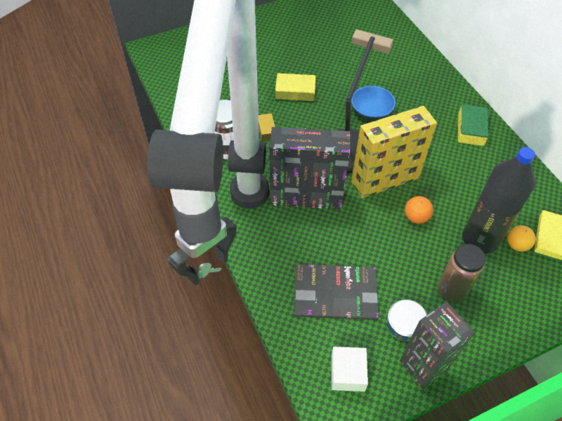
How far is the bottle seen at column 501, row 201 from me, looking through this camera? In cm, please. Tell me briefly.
Roughly 118.7 cm.
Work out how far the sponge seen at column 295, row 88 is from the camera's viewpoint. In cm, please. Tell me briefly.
It's about 160.2 cm away.
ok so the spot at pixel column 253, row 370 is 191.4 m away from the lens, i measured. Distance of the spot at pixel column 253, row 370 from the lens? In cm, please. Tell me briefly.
It looks closer to 191.4 cm, so I'd double-check that 191.4 m.
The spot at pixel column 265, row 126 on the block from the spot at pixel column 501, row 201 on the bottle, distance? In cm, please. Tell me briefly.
About 63.9 cm apart.
